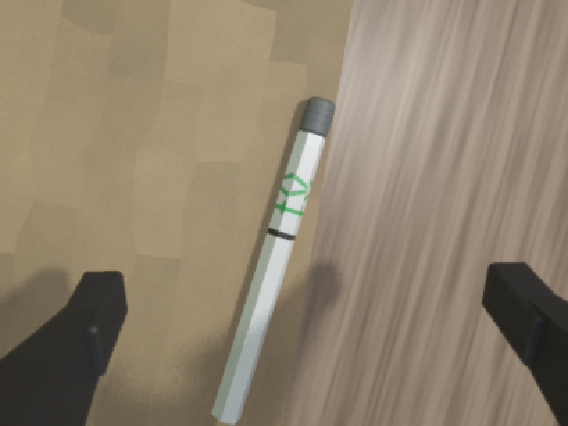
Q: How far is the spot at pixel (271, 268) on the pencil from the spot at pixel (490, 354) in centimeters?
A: The straight-line distance between the spot at pixel (271, 268) on the pencil and the spot at pixel (490, 354) is 8.4 centimetres.
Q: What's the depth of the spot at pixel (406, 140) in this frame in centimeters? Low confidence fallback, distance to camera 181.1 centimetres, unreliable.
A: The camera sees the spot at pixel (406, 140) at a depth of 15.7 centimetres.
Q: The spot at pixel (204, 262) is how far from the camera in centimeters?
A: The camera sees the spot at pixel (204, 262) at a depth of 14.6 centimetres.
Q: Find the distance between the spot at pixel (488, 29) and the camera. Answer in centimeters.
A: In camera coordinates, the spot at pixel (488, 29) has a depth of 16 centimetres.
